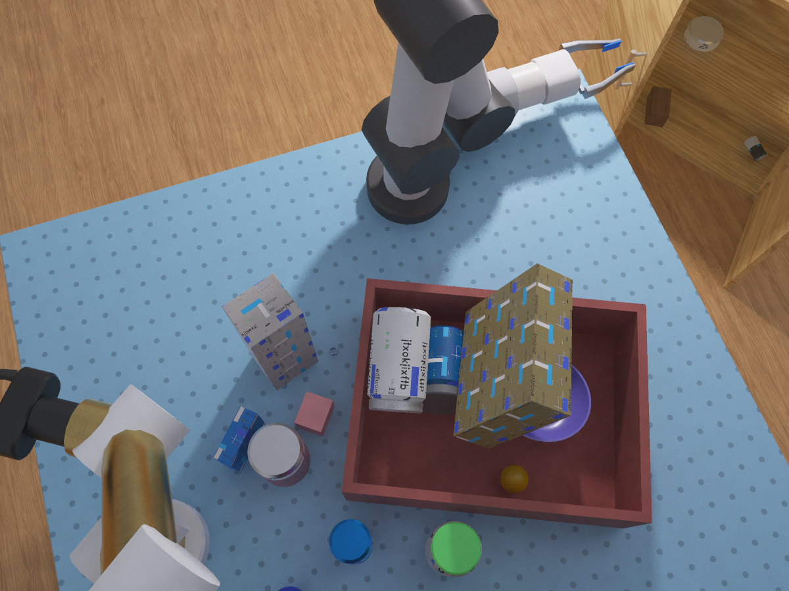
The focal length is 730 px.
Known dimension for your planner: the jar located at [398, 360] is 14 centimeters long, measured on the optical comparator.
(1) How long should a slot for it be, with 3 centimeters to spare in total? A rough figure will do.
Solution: 17 centimeters.
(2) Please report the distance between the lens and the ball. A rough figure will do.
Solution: About 106 centimeters.
